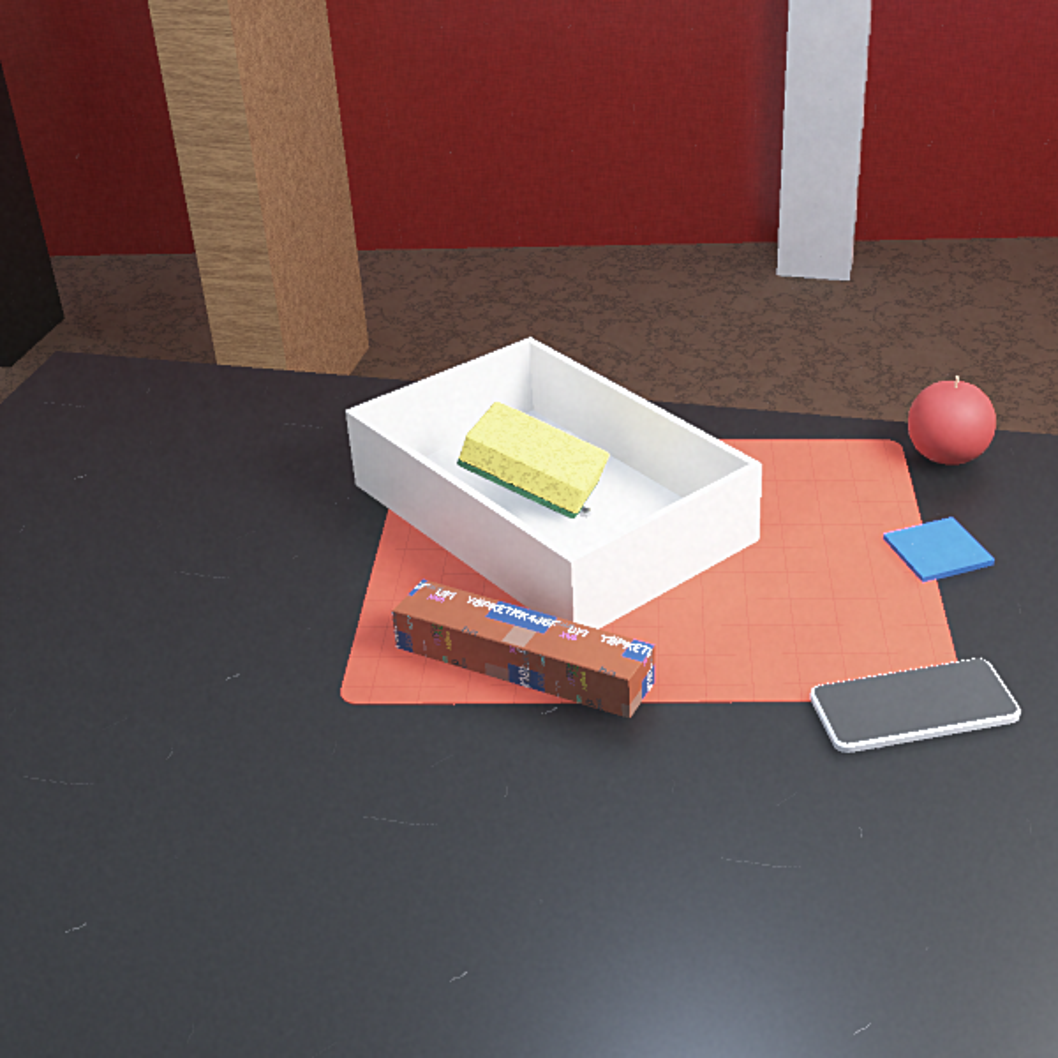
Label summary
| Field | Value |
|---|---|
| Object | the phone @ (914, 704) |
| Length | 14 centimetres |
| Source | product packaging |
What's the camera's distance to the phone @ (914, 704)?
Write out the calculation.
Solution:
True size = 14.0 cm (given)
Endpoints: (822, 721), (1006, 688)
Apparent size = sqrt((1006 - 822)**2 + (721 - 688)**2) = 187 px
Focal length ~ 1510 px
Depth = focal length * true size / apparent size = 1510 * 14.0 / 187 = 113.0 cm
